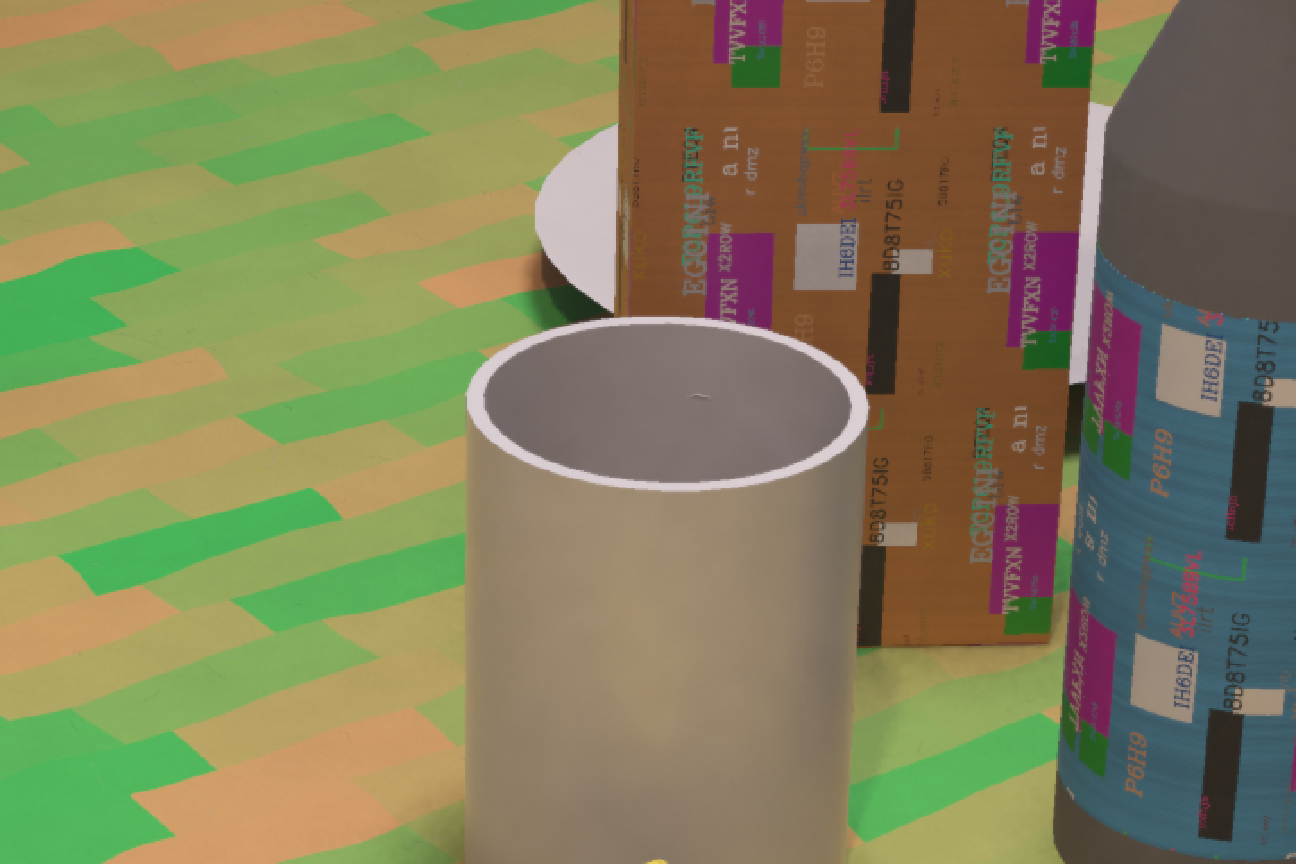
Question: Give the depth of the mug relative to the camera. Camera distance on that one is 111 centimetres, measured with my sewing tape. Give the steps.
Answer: Distance = 111.0 cm (given)
No estimate is needed, so the answer is 111.0 cm.
